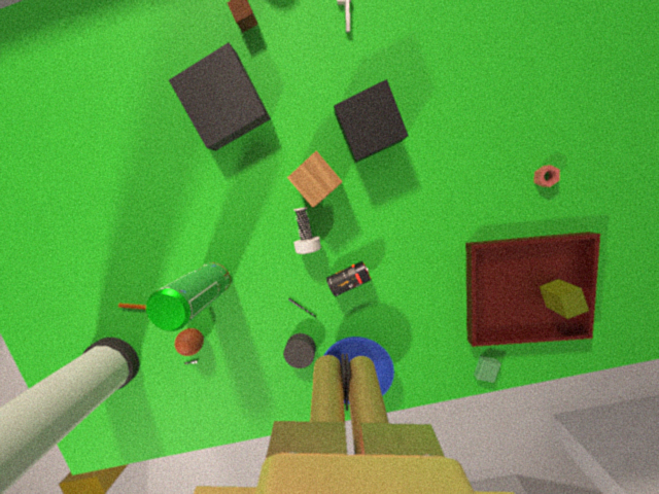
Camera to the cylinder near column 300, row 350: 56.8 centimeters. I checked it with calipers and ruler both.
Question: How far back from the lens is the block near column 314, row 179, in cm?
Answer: 47.1

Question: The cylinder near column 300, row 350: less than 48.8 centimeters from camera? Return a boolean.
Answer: False

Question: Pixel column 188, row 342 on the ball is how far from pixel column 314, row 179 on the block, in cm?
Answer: 39.2

